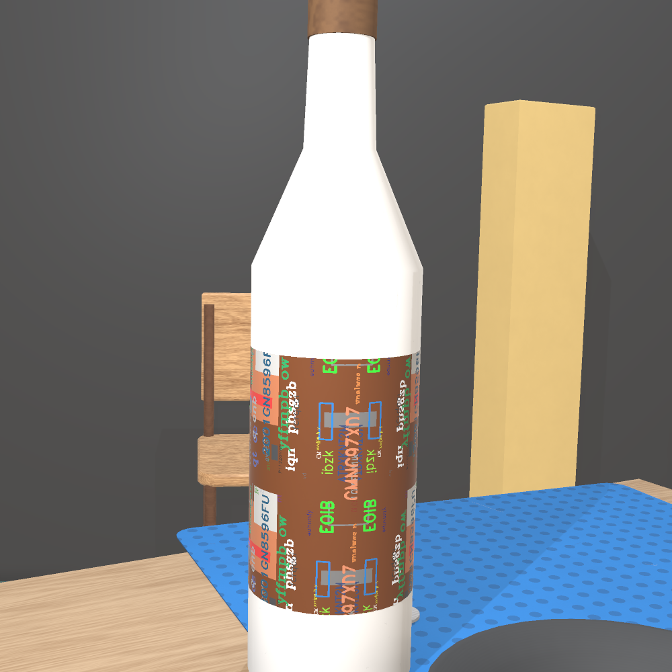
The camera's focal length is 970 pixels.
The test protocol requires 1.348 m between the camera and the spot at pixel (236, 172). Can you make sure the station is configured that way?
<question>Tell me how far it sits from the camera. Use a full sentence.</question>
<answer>Measured from the camera, the spot at pixel (236, 172) is 2.721 m away.</answer>
